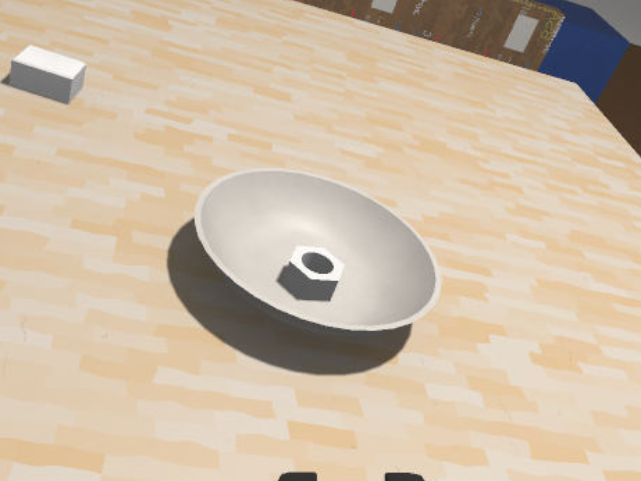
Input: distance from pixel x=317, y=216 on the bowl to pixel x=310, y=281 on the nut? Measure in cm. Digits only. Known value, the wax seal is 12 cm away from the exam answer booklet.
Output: 6.7
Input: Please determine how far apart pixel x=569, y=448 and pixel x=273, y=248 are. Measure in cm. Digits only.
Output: 17.2
